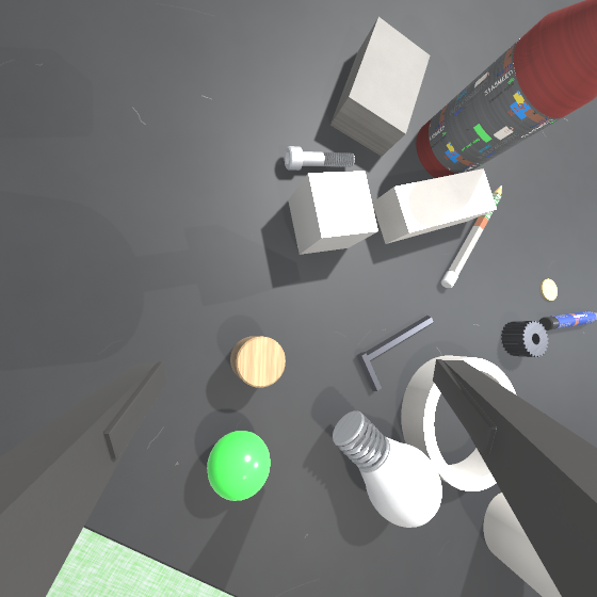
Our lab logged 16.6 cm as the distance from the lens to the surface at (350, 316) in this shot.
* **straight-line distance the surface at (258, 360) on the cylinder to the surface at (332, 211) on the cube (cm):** 7.1
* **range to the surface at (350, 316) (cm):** 16.6
